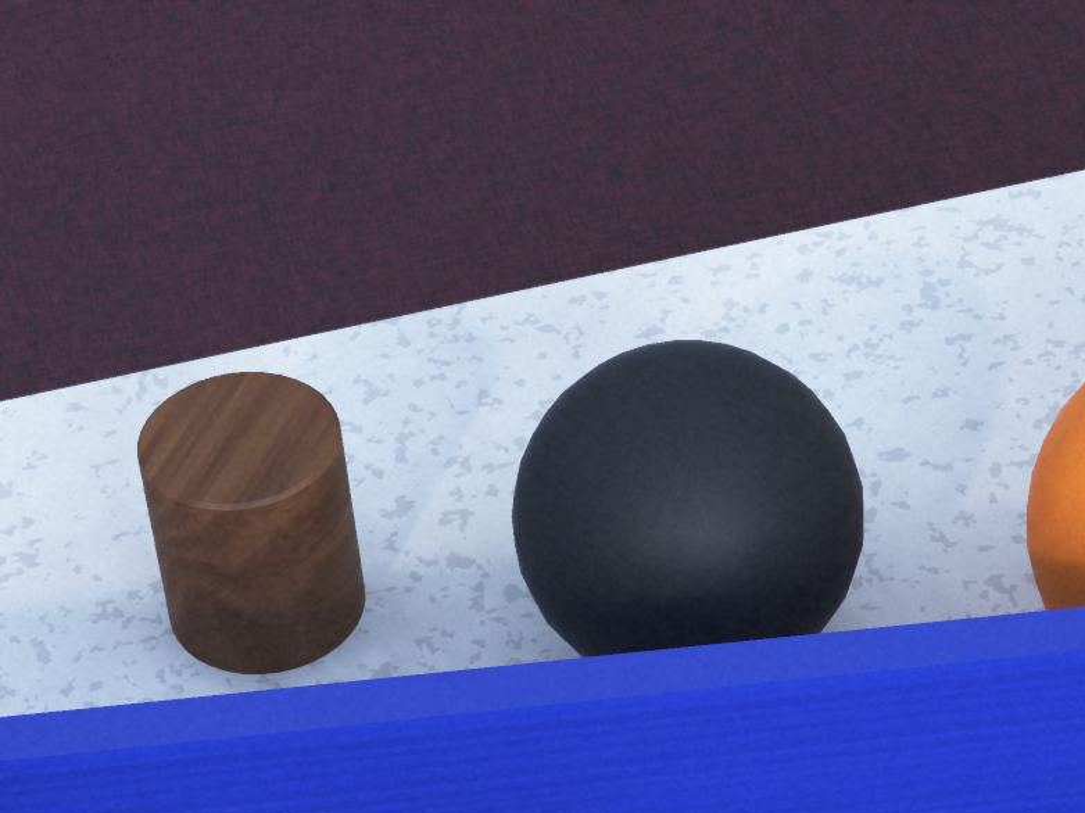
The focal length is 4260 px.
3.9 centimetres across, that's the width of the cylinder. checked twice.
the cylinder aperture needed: 3.9 centimetres
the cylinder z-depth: 81.7 centimetres
